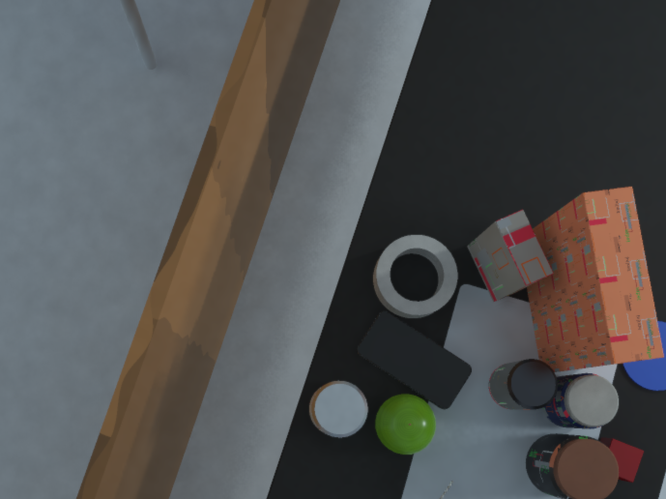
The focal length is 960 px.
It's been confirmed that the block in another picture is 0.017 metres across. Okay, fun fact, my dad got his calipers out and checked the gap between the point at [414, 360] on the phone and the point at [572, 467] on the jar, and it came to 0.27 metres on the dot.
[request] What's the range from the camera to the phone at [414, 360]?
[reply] 1.4 metres.
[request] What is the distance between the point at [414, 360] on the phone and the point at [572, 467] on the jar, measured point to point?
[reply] 0.27 metres.
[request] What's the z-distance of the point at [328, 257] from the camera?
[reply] 2.17 metres.
